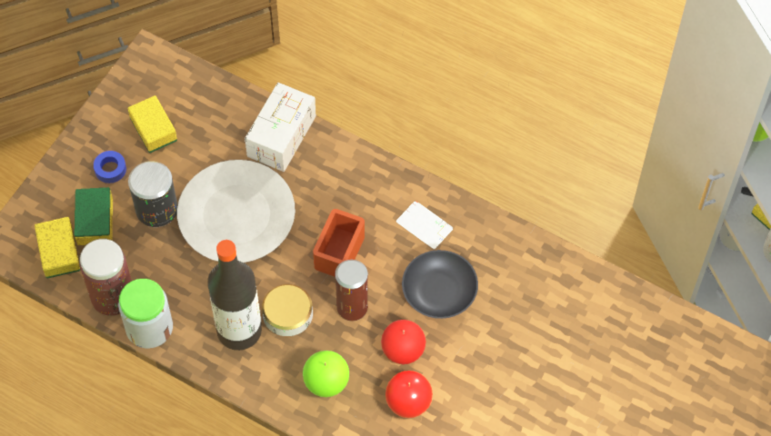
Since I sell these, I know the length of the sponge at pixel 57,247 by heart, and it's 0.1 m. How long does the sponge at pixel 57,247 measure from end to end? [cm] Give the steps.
Real size ≈ 10.0 cm (as stated)
So the length is 10.0 cm.
